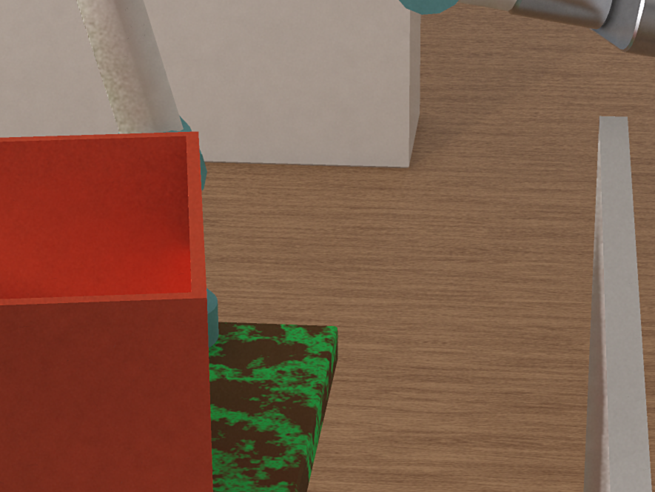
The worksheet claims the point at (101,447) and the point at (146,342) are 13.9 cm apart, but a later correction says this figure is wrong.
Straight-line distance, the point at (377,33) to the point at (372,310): 72.3 cm.
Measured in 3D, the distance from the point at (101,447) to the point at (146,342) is 6.6 cm.
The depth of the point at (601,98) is 462.9 cm.
